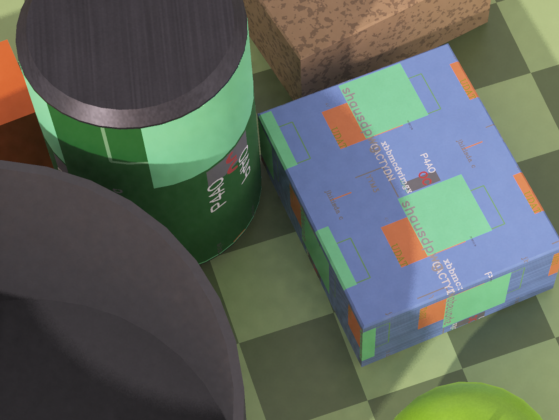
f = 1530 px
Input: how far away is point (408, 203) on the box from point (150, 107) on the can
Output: ~11.2 cm
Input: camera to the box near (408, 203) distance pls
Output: ~54.1 cm
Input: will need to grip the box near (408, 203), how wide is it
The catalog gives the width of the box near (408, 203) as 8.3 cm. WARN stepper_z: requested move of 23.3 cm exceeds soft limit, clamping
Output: 8.3 cm
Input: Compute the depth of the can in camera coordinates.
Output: ~47.3 cm
